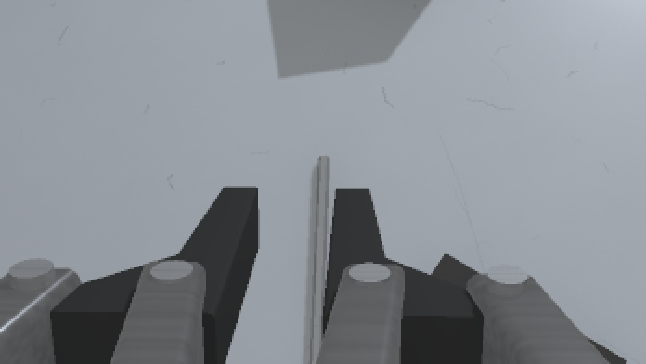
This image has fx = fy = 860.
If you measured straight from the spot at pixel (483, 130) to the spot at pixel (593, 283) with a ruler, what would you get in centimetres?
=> ~5.6 cm
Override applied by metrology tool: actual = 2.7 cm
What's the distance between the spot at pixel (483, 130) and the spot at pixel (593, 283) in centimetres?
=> 2.7 cm
